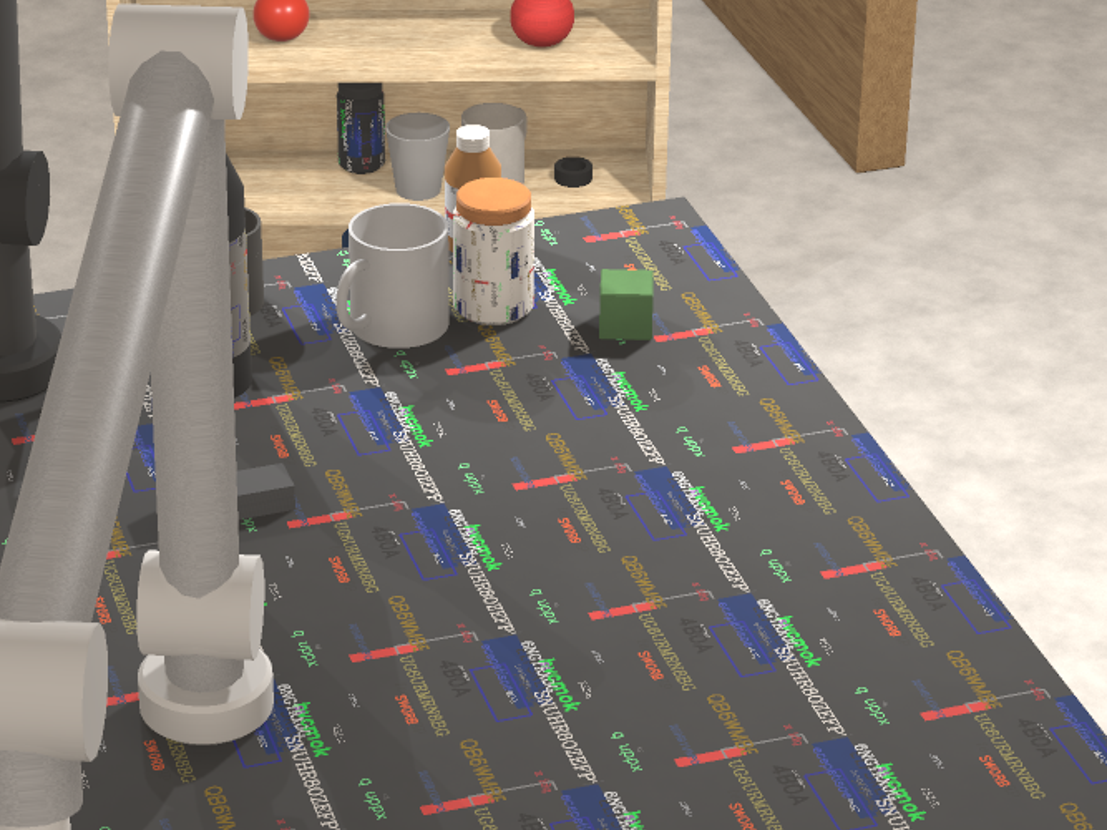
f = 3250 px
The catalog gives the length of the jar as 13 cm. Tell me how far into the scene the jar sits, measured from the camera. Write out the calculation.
Physical size = 13.0 cm (as stated)
Endpoints: (493, 178), (493, 324)
Size in the image = 324 - 178 = 146 px
Depth = focal length × physical size / size in the image = 3250 × 13.0 / 146 = 289.4 cm
